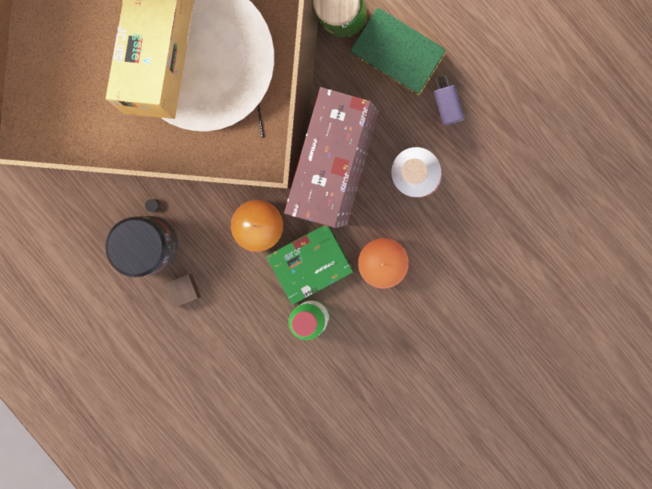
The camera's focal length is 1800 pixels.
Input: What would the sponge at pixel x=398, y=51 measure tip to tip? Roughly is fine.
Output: Roughly 10cm.
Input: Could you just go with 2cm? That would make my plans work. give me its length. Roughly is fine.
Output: Roughly 10cm.
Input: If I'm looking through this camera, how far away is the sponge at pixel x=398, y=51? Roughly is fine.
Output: Roughly 229cm.
